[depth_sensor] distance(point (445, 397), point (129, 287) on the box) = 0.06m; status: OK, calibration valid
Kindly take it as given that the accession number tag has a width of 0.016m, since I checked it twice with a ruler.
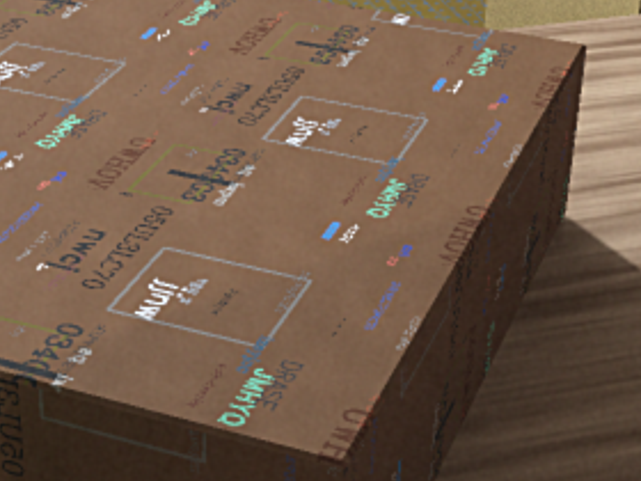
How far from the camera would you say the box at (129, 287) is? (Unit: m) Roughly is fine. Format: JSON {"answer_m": 0.26}
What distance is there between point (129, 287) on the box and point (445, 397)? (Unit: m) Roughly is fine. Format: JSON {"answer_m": 0.06}
